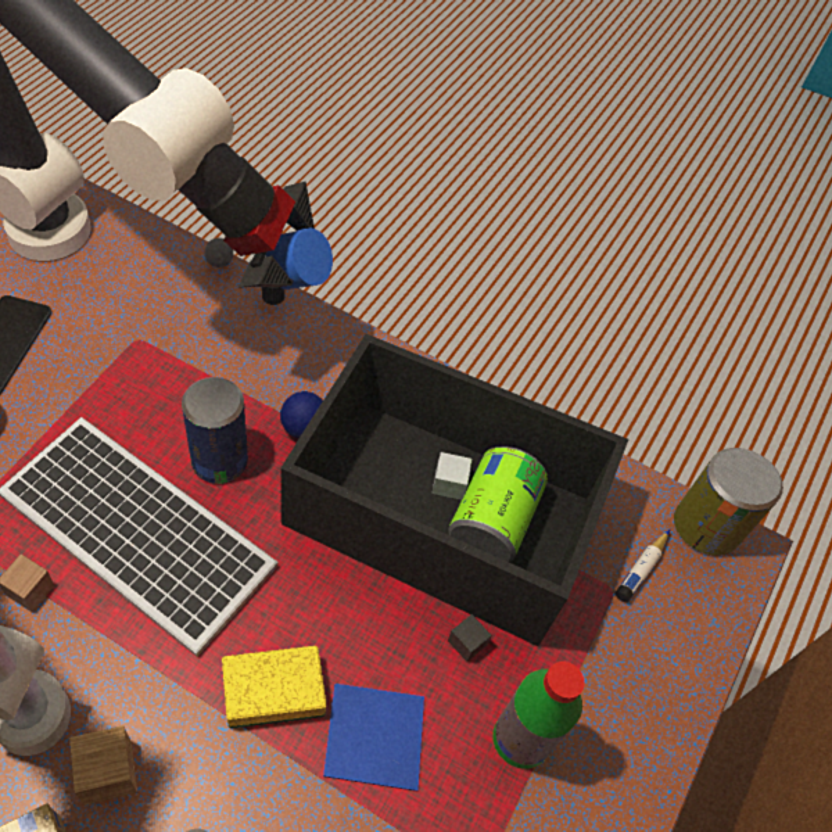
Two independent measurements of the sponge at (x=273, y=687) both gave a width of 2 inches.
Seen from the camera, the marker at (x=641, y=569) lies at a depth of 29.9 inches.
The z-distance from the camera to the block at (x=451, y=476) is 31.1 inches.
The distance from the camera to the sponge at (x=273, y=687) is 27.1 inches.
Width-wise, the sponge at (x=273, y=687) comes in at 2 inches.
